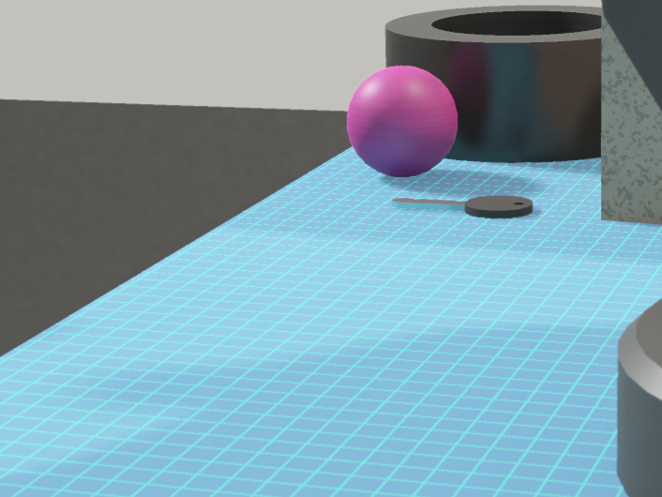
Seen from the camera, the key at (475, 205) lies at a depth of 0.7m.
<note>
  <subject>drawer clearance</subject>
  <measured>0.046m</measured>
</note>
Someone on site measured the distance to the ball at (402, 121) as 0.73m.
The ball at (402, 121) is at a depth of 0.73m.
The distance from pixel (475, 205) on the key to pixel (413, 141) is 0.05m.
